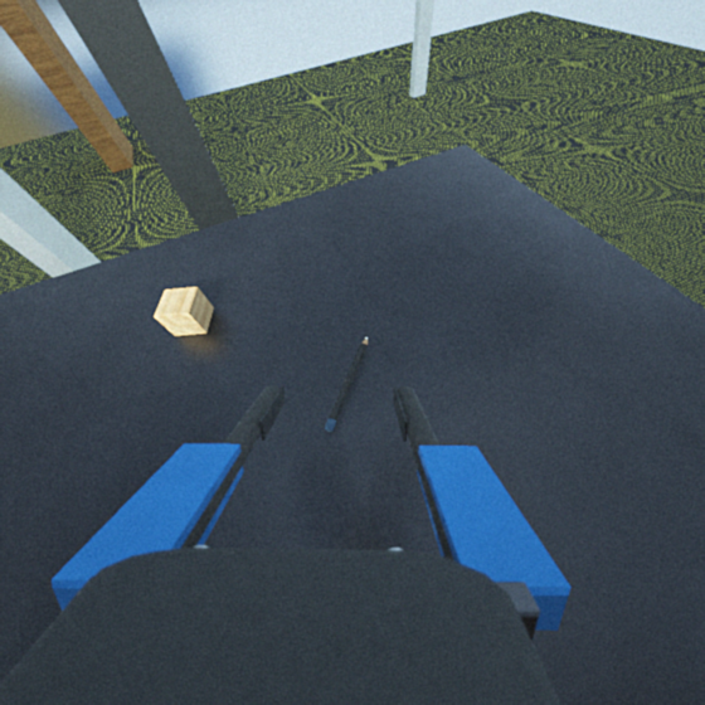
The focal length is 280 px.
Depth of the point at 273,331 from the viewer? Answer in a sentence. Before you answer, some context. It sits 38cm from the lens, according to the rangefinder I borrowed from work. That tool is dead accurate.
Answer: The point at 273,331 is at a depth of 38cm.
